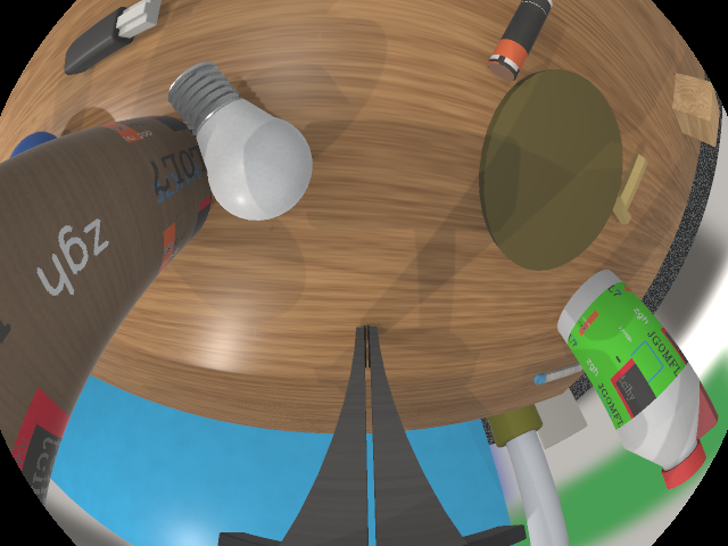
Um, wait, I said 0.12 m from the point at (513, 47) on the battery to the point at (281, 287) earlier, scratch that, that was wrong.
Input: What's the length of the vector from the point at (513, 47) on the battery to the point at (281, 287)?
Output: Somewhere around 0.126 m.
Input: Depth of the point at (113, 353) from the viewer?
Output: 0.133 m or so.
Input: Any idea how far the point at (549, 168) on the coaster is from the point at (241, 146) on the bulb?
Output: Looks like 0.105 m.
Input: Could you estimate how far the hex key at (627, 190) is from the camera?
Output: Roughly 0.073 m from the viewpoint.
